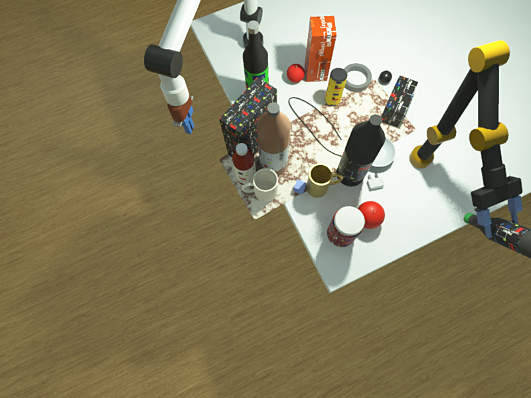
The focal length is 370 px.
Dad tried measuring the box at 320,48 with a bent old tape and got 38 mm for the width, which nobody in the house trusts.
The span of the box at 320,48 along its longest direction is 213 mm.
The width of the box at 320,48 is 82 mm.
